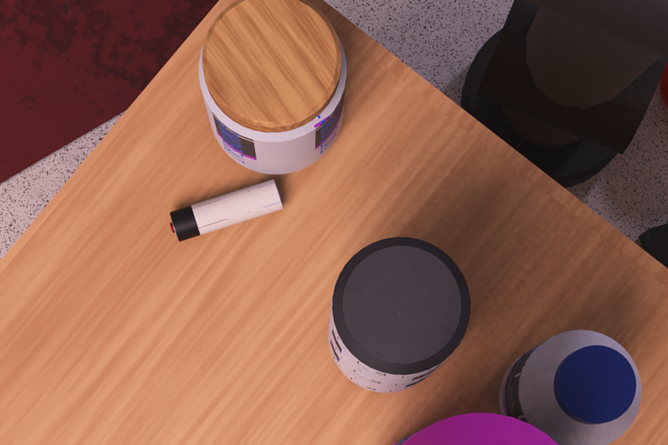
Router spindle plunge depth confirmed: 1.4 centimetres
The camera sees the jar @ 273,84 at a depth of 69.6 centimetres.
